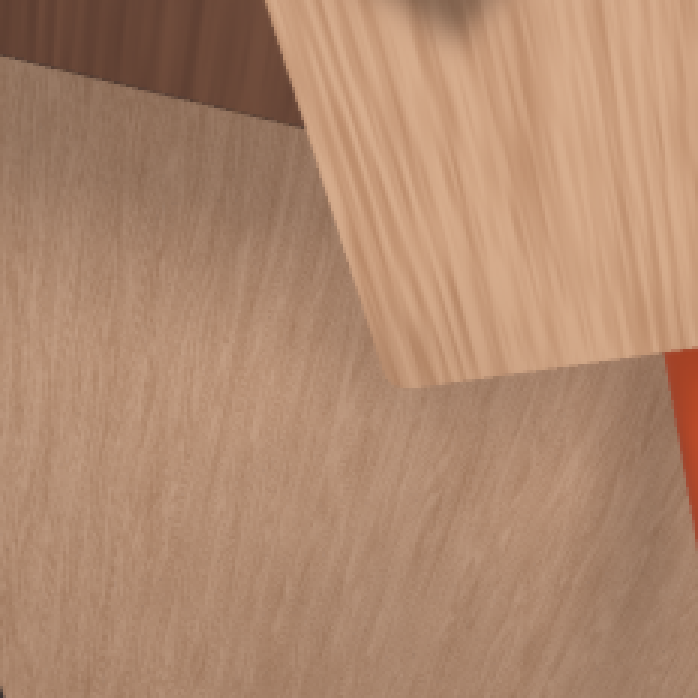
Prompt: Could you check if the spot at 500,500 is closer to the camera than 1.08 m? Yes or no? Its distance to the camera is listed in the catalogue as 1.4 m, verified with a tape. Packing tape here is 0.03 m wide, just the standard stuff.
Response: No

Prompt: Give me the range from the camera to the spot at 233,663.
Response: 1.65 m

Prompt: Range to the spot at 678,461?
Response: 1.33 m

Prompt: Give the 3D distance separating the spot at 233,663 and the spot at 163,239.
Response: 0.69 m

